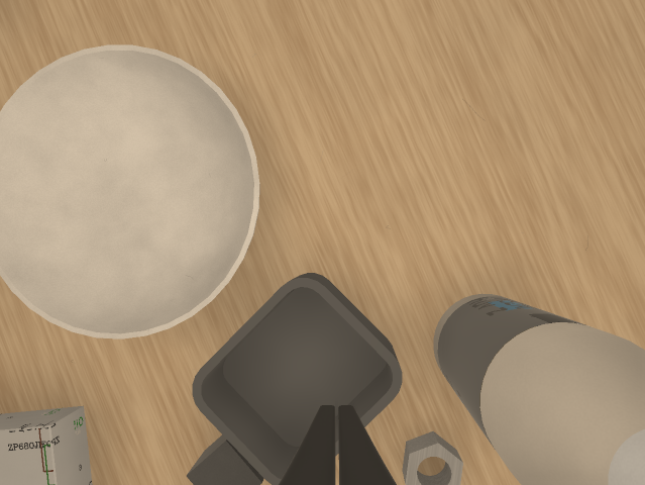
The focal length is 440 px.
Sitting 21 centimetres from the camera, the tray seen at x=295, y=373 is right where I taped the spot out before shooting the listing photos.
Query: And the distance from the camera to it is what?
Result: 21 centimetres
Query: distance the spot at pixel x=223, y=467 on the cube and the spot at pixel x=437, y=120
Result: roughly 18.6 centimetres
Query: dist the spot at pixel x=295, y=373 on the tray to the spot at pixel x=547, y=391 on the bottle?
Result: roughly 12.7 centimetres
